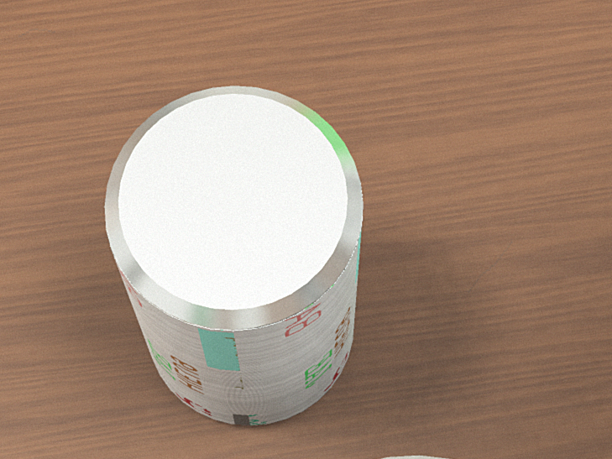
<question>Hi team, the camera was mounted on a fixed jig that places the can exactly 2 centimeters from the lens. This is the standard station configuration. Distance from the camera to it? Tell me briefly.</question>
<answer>Roughly 42 centimeters. The 2 centimeters figure must have the wrong number or unit.</answer>
